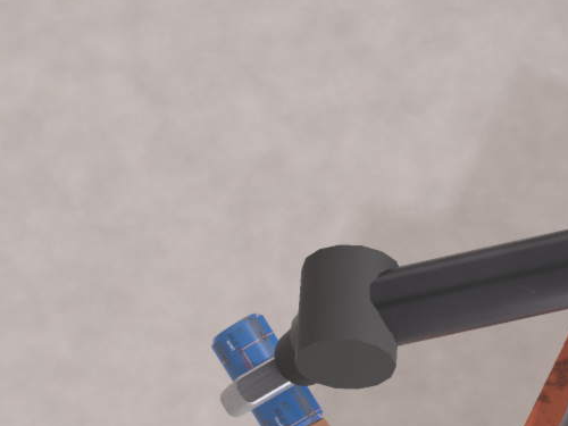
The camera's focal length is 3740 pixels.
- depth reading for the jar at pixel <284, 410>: 380 cm
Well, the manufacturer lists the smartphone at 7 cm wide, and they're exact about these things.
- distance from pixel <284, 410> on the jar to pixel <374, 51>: 186 cm
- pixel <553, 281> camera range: 353 cm
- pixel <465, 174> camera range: 548 cm
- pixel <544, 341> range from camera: 533 cm
